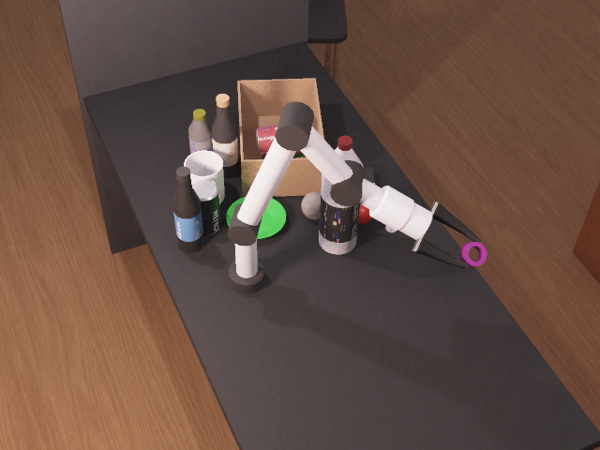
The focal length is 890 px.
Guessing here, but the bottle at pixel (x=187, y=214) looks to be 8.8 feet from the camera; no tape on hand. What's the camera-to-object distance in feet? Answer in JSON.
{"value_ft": 6.3}
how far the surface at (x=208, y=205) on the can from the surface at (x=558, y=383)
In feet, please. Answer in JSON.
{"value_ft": 2.7}
